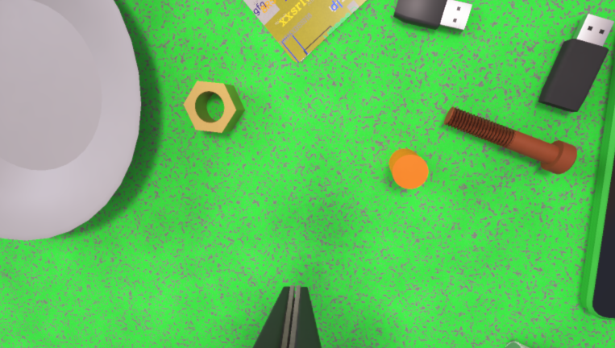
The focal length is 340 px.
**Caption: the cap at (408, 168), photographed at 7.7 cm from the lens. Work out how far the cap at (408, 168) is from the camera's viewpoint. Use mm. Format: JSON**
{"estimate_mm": 77}

